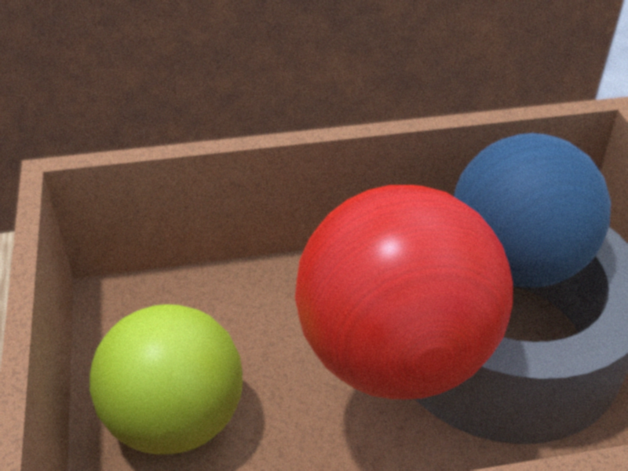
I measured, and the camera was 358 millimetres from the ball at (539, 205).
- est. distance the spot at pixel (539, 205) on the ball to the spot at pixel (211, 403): 162 millimetres
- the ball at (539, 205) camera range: 358 millimetres
